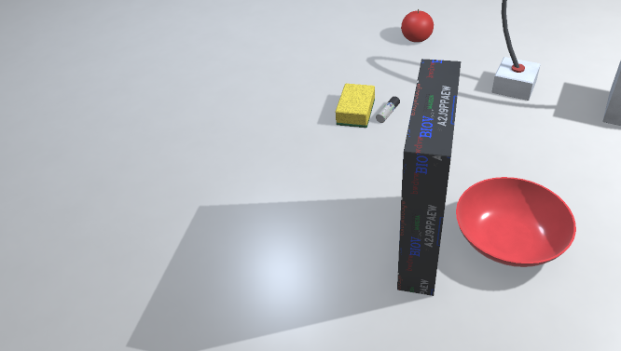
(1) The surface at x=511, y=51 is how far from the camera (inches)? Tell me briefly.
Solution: Roughly 45.2 inches.
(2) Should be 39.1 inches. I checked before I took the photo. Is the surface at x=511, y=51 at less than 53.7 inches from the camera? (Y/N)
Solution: Y
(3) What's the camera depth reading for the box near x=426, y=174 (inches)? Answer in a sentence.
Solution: The camera is 23.1 inches from the box near x=426, y=174.
